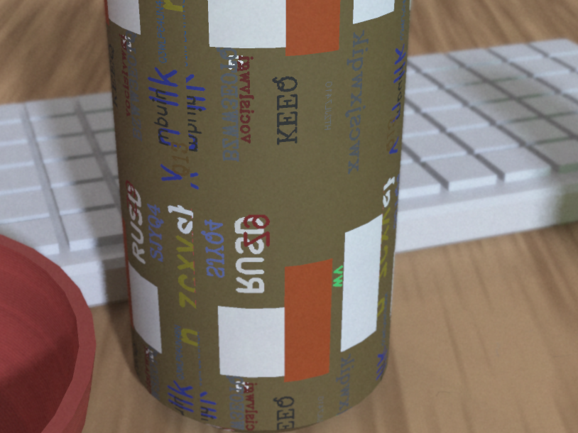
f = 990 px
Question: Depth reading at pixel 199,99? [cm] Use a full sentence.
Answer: The camera sees pixel 199,99 at a depth of 18 centimeters.

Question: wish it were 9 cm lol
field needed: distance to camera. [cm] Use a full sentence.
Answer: The camera sees pixel 199,99 at a depth of 18 centimeters.

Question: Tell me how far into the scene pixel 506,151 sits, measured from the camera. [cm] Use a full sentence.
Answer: In camera coordinates, pixel 506,151 has a depth of 31.9 centimeters.

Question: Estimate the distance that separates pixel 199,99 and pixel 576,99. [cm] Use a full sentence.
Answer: The vector from pixel 199,99 to pixel 576,99 has a length of 21.9 centimeters.

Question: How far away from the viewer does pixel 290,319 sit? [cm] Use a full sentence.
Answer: The camera depth at pixel 290,319 is 20.1 centimeters.

